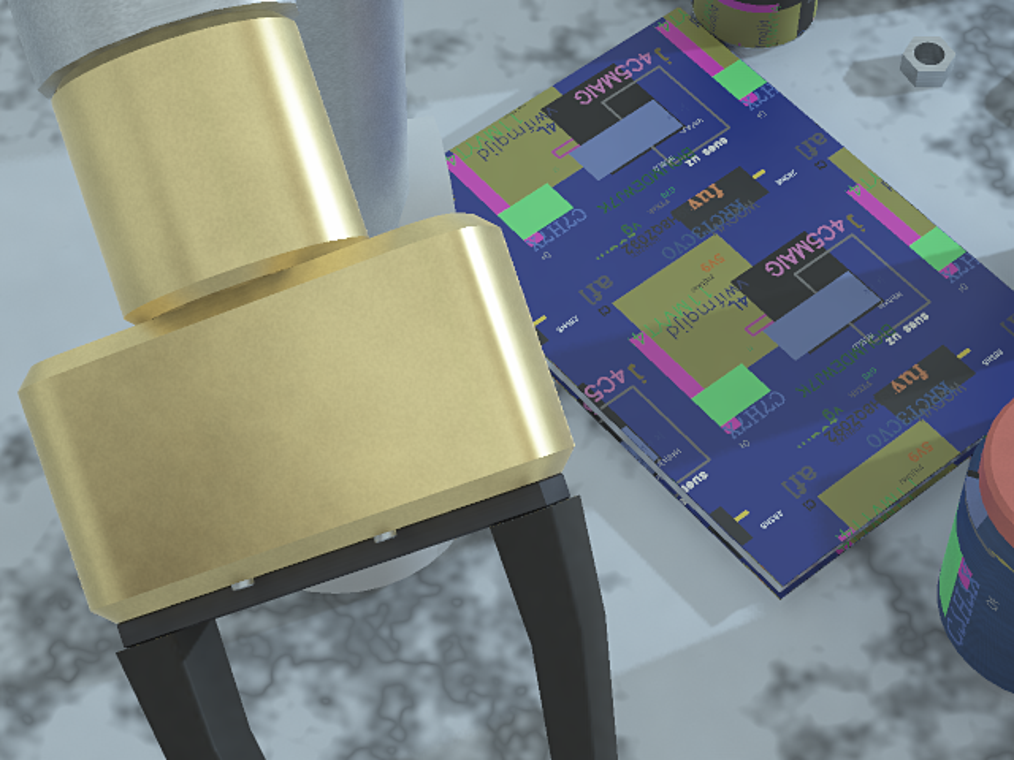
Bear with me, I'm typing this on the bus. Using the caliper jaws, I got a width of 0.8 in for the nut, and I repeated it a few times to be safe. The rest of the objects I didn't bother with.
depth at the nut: 41.5 in
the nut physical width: 0.8 in
